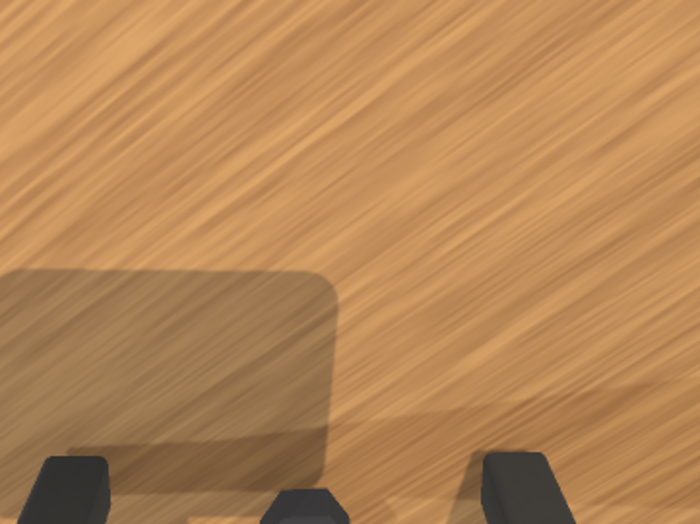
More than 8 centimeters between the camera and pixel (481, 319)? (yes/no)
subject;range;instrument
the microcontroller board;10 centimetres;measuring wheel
Yes.
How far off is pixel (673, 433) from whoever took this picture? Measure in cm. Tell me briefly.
The z-distance from the camera to pixel (673, 433) is 12.4 centimeters.
